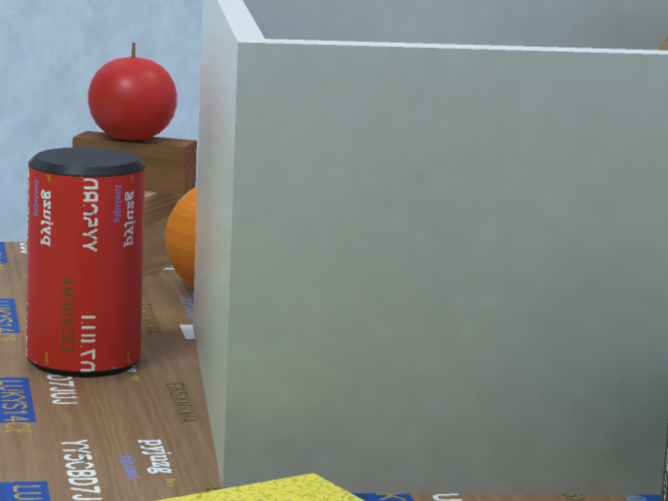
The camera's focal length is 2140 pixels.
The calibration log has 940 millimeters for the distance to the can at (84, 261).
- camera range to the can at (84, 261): 940 millimeters
